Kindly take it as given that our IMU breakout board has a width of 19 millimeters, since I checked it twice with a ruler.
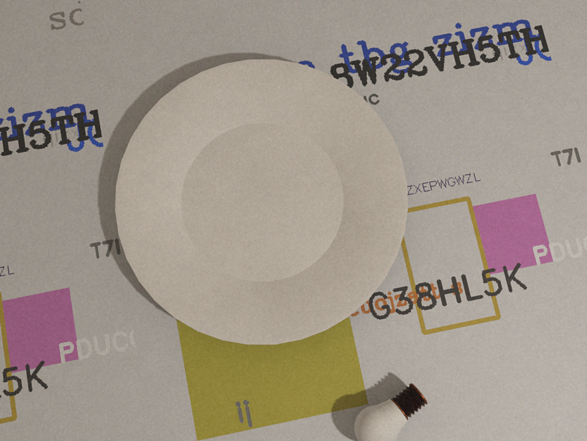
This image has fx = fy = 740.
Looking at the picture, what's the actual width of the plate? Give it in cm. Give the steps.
Depth ≈ 48.9 cm
Edge pixels: (115, 202), (407, 202)
Span in pixels = 407 - 115 = 292 px
Real span = depth * span in pixels / focal length = 48.9 * 292 / 740 = 19.3 cm
